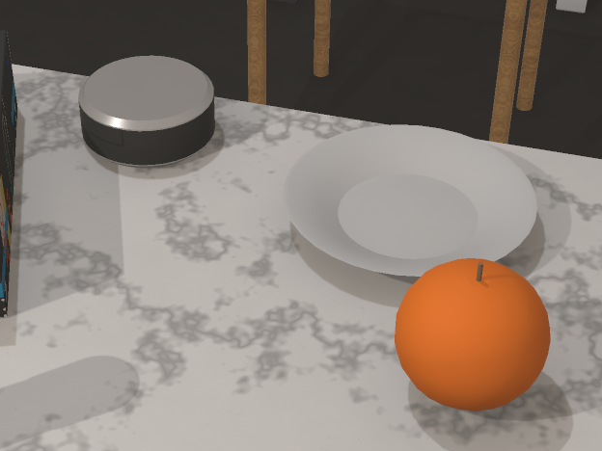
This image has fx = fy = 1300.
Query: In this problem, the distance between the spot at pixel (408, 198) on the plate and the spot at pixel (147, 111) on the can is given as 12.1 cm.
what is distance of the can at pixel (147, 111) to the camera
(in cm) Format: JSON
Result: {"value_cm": 57.2}
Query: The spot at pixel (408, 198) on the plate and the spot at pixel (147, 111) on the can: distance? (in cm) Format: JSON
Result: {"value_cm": 12.1}
